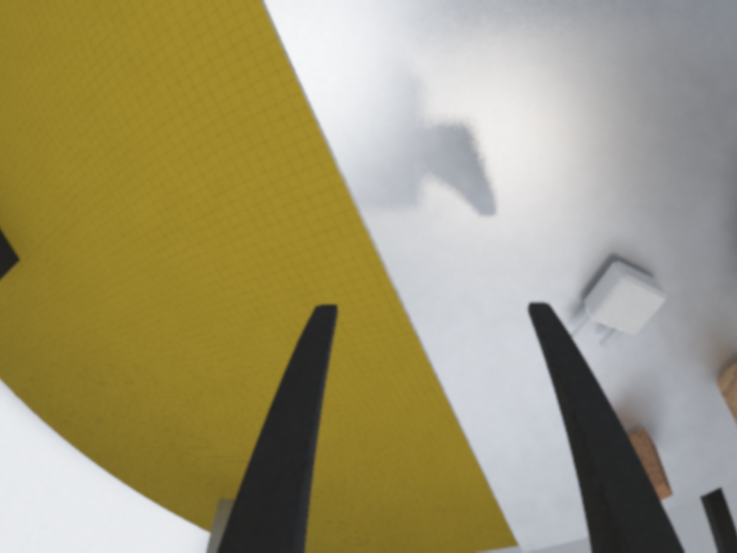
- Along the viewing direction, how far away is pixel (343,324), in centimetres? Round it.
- about 120 centimeters
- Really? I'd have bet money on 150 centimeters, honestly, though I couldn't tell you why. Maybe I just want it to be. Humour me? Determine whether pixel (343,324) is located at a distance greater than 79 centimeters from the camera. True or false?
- true
